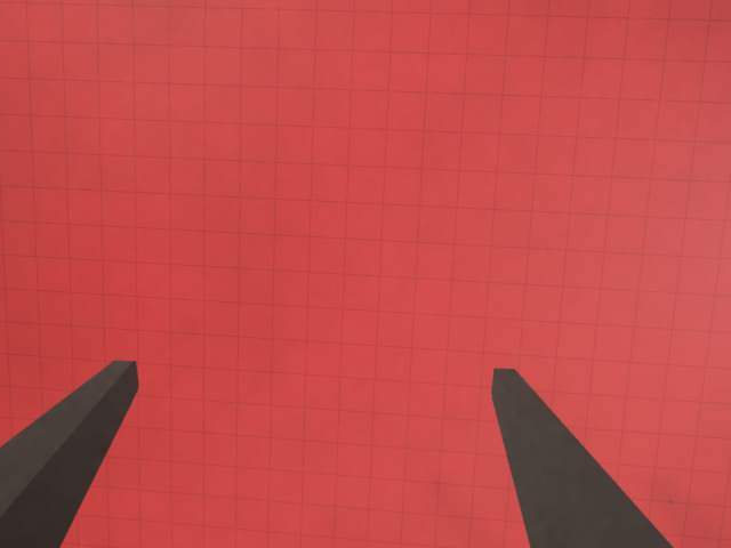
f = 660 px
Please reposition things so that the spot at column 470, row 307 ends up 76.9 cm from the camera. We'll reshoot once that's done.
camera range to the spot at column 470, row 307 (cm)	24.6
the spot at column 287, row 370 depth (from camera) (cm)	25.6
